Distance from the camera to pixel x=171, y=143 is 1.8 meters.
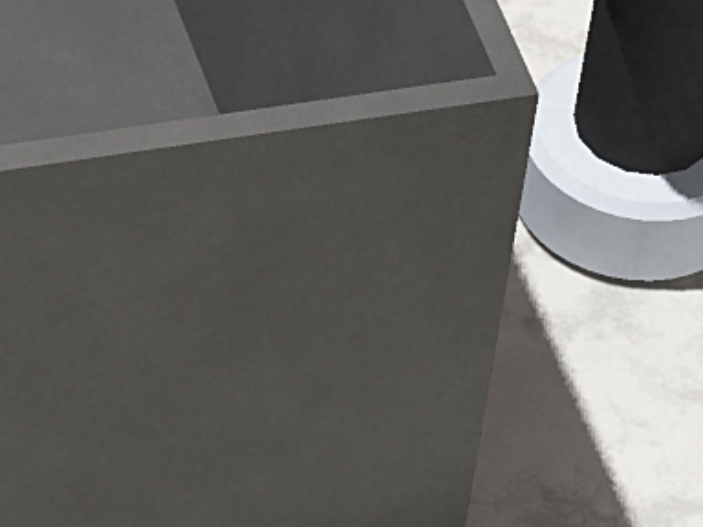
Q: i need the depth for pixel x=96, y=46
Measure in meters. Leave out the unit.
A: 2.19
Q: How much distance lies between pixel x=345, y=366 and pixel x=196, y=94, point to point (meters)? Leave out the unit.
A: 0.3
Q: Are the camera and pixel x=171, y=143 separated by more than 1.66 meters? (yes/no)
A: Yes
